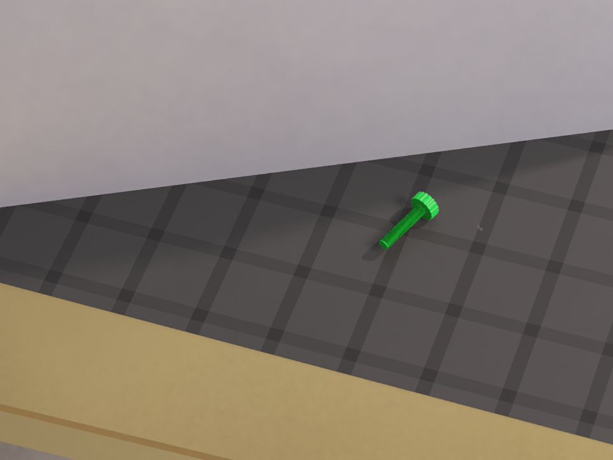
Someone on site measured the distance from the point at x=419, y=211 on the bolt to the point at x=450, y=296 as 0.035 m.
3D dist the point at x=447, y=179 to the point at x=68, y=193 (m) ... 0.137
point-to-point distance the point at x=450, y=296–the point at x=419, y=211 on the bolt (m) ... 0.035
